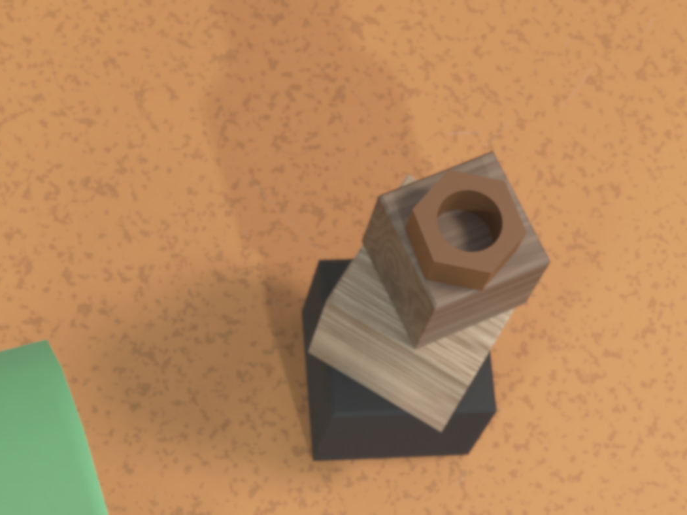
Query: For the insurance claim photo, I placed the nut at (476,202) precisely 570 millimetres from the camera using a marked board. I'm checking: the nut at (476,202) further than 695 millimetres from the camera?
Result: nope
